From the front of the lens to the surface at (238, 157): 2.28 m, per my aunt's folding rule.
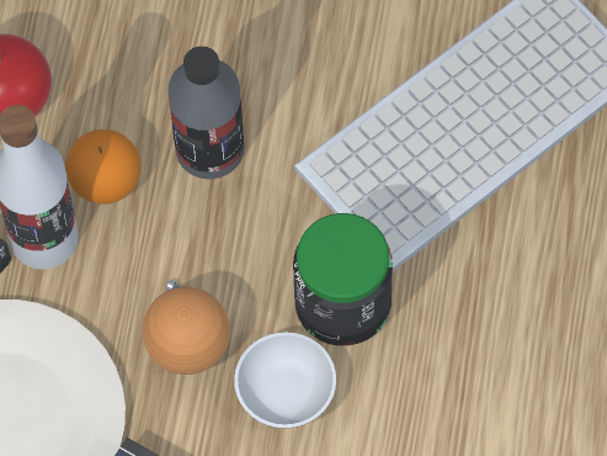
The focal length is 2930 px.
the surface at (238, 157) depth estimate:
2.28 m.
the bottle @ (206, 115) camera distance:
2.19 m.
